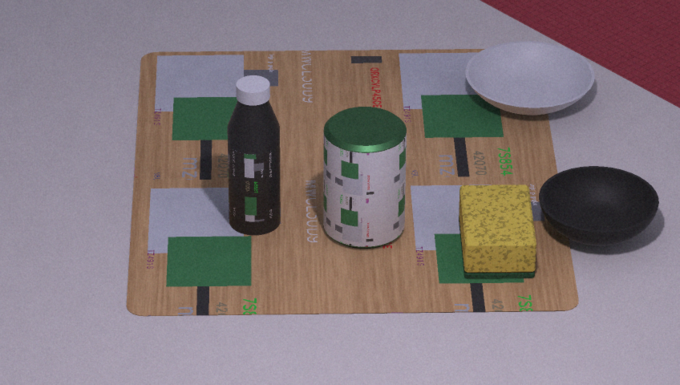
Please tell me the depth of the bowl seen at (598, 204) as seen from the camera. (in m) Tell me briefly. Estimated at 2.65m.
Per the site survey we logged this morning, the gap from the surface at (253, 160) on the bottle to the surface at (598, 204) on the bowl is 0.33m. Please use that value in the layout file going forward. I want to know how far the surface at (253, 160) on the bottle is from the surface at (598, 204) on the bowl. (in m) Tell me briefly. It comes to 0.33m.
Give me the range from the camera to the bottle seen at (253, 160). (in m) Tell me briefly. The camera is 2.59m from the bottle seen at (253, 160).
